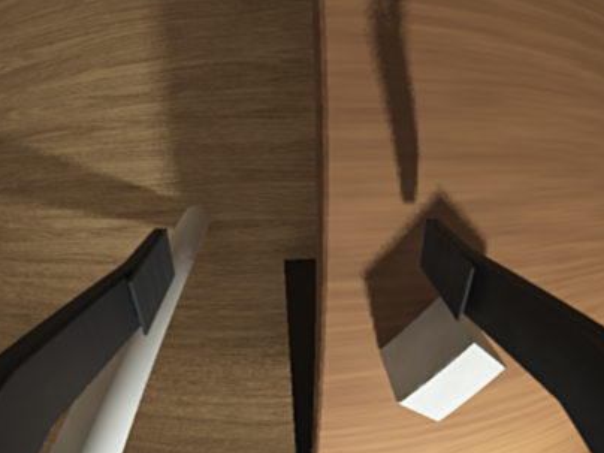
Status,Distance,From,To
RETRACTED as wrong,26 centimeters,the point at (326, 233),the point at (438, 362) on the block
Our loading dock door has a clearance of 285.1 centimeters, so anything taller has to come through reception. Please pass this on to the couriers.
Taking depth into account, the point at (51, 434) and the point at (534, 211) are 272.8 centimeters apart.
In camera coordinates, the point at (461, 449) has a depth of 25.3 centimeters.
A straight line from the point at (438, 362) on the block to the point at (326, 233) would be 8.1 centimeters long.
